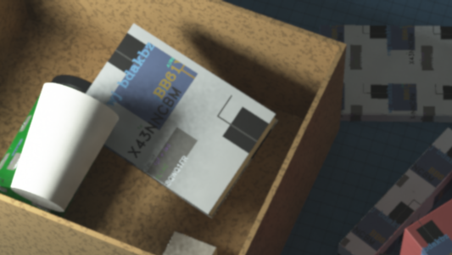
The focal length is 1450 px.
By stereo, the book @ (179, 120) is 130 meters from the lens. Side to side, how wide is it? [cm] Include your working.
130 meters can't be right, so I'll go by the picture.
Distance ~ 150.8 cm
Edge pixels: (140, 169), (206, 69)
Apparent size = sqrt((206 - 140)**2 + (169 - 69)**2) = 120 px
Actual size = distance * apparent size / focal length = 150.8 * 120 / 1450 = 12.5 cm
